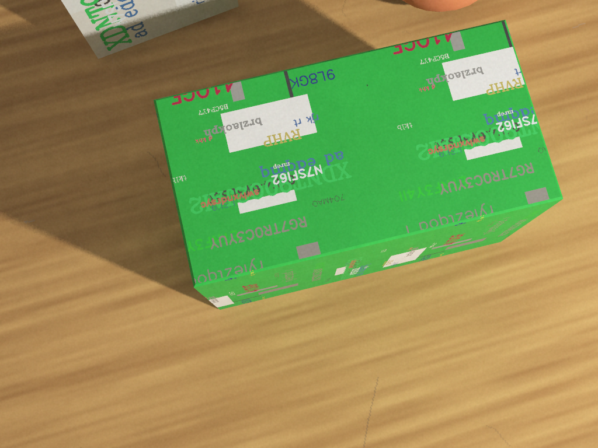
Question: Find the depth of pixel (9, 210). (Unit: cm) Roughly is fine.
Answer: roughly 32 cm

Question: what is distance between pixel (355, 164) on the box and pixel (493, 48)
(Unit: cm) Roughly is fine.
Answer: roughly 6 cm

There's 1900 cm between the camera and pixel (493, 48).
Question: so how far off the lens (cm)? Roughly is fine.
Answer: About 25 cm, going by the photo. Is 1900 cm a typo?

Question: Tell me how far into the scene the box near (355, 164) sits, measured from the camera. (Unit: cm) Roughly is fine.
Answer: roughly 24 cm

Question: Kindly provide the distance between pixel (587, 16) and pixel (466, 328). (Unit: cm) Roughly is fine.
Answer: roughly 15 cm

